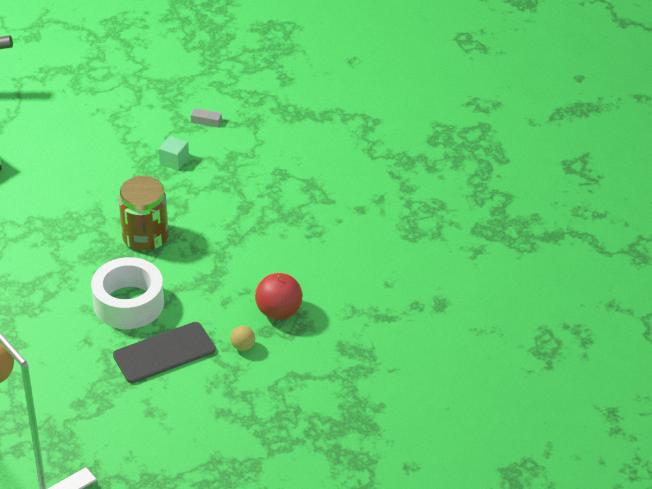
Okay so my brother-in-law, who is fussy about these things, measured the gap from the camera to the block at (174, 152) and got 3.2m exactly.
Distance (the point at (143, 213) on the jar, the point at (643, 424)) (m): 0.8
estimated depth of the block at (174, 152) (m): 3.2
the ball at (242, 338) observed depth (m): 2.9
